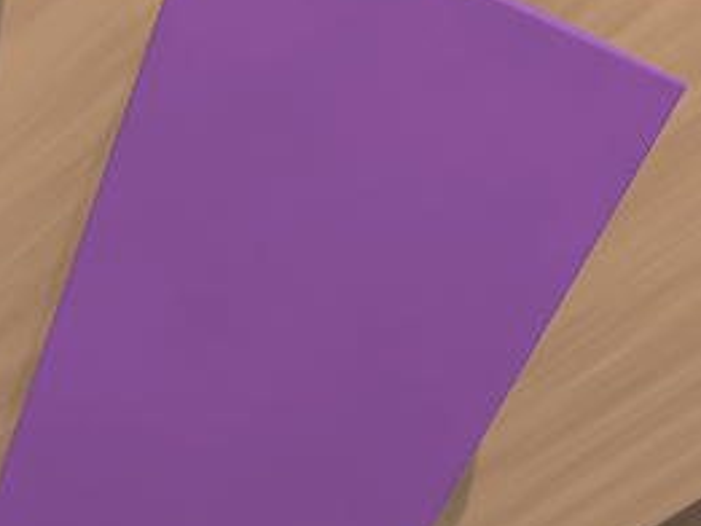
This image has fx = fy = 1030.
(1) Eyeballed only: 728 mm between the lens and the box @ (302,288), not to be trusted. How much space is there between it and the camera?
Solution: 209 mm
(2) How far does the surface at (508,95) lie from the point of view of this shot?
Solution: 199 mm
